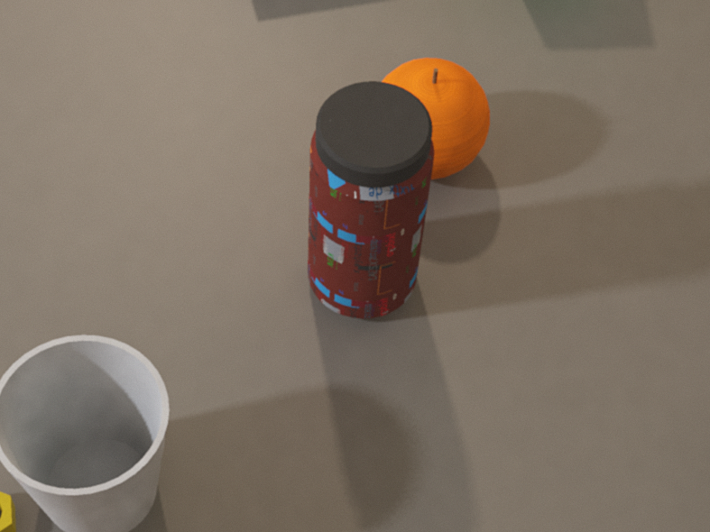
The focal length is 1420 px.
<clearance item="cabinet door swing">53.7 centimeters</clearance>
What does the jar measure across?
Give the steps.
Depth ≈ 69.5 cm
Edges: (309, 196), (426, 203)
Size in the image = √((426 − 309)² + (203 − 196)²) = 117 px
Actual size = depth × size in the image / focal length = 69.5 × 117 / 1420 = 5.7 cm
